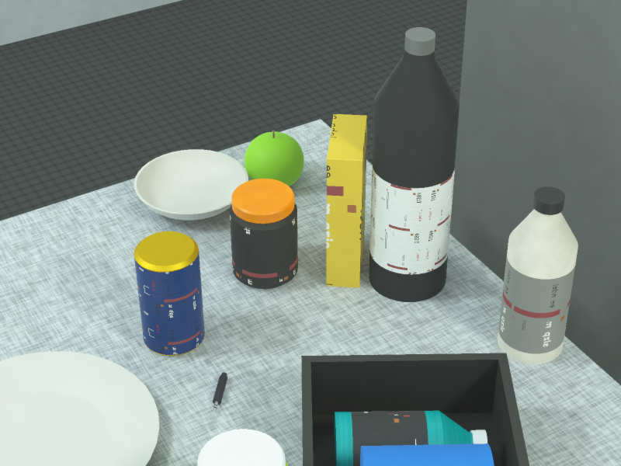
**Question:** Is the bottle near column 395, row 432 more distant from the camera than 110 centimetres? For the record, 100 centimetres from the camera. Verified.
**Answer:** no

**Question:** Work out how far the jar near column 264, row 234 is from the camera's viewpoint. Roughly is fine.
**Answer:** 119 centimetres

